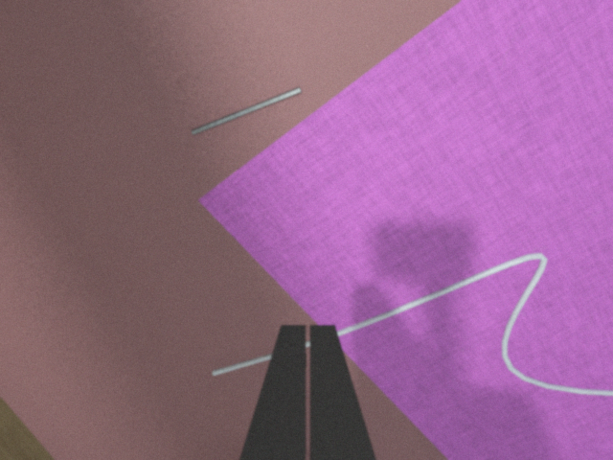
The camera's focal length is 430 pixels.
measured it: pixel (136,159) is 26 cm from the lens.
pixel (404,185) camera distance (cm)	26.2
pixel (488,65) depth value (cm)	22.6
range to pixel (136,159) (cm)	26
